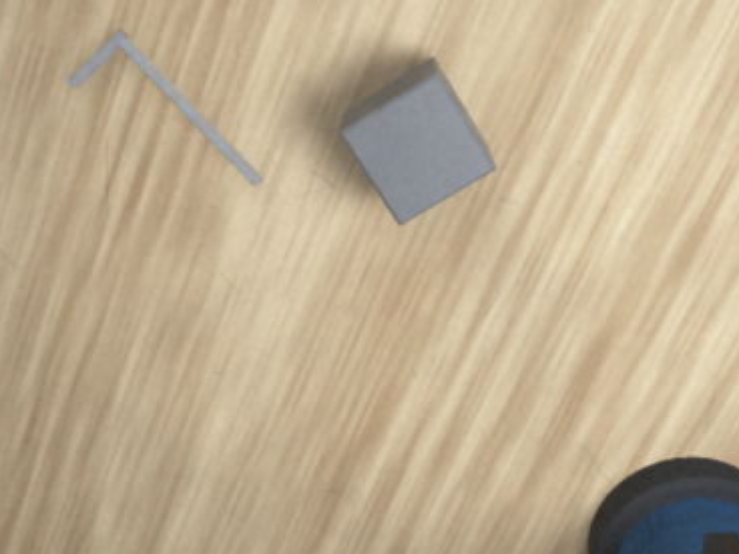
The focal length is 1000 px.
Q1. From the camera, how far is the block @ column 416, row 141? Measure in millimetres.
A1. approximately 361 mm

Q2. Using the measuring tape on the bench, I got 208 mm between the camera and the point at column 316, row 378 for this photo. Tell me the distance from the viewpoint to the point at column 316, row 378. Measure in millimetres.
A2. 208 mm

